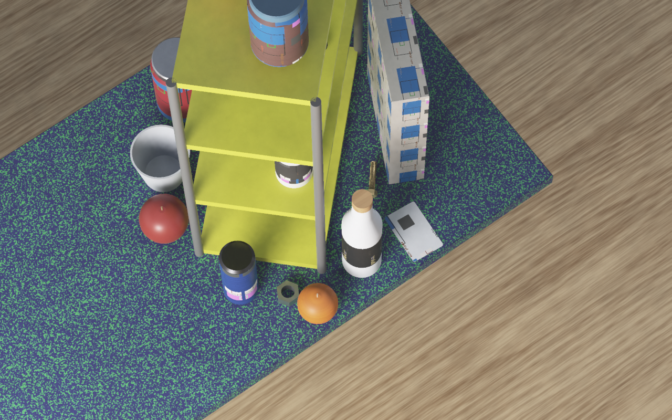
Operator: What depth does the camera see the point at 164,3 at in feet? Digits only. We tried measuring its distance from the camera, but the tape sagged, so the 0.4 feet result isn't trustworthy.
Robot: 14.6
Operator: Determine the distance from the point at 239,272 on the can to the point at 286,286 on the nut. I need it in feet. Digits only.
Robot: 0.5
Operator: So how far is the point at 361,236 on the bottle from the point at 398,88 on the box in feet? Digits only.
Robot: 0.7
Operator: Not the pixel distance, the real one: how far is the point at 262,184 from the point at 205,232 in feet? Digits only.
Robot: 0.7
